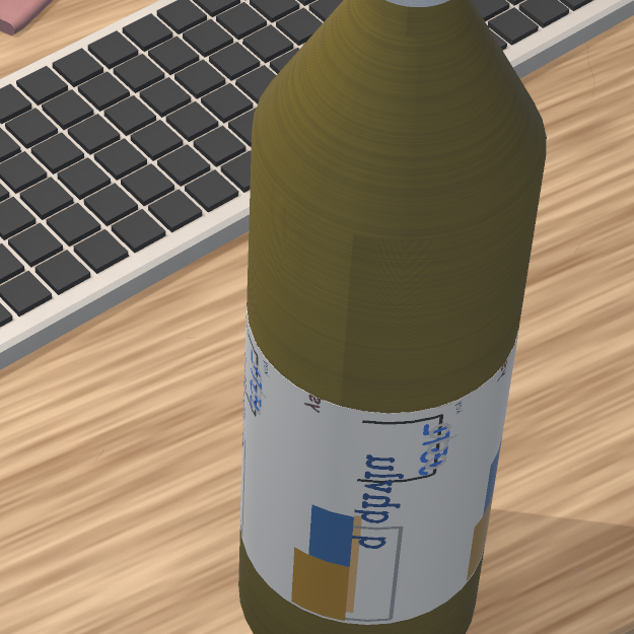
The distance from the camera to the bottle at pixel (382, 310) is 711 millimeters.
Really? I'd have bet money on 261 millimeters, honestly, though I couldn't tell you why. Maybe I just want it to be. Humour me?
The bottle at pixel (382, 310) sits 711 millimeters from the camera.
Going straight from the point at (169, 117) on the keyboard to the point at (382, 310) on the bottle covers 339 millimeters.
